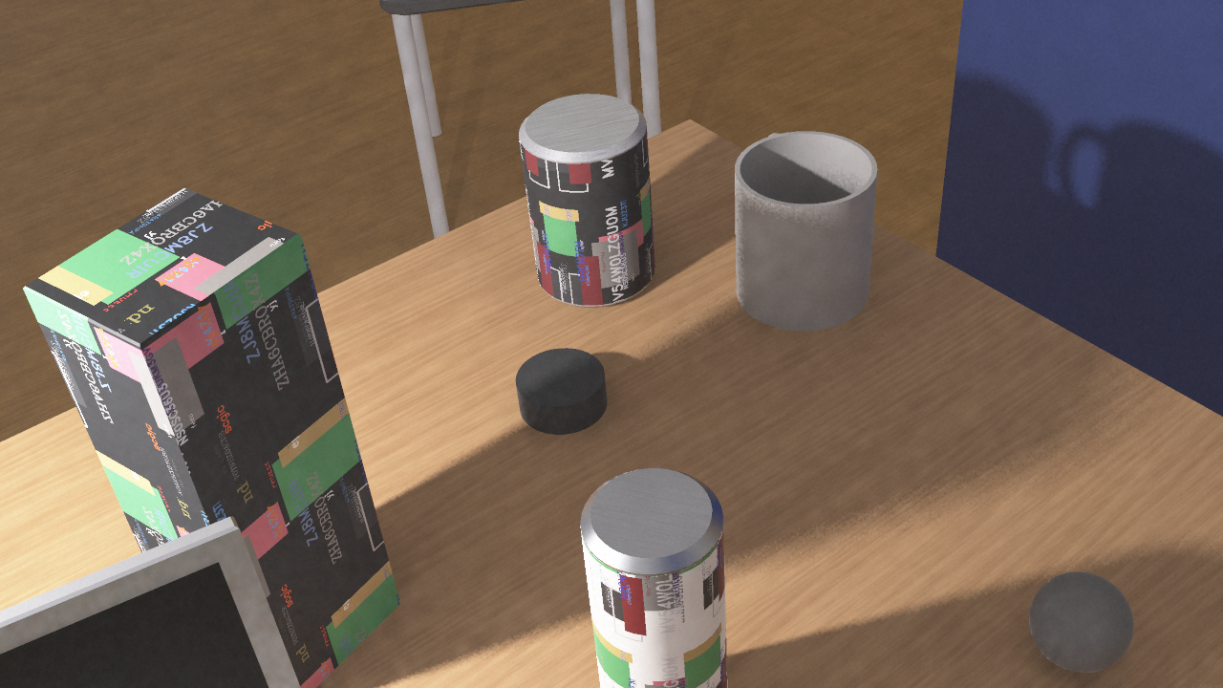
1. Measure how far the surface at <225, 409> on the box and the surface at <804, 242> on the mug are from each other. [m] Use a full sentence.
A straight line from the surface at <225, 409> on the box to the surface at <804, 242> on the mug would be 0.355 m long.
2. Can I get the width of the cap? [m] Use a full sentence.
Measured across, the cap comes to 0.048 m.
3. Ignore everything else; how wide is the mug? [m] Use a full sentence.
The true width of the mug is 0.077 m.
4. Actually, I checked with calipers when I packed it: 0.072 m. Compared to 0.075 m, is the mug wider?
No.
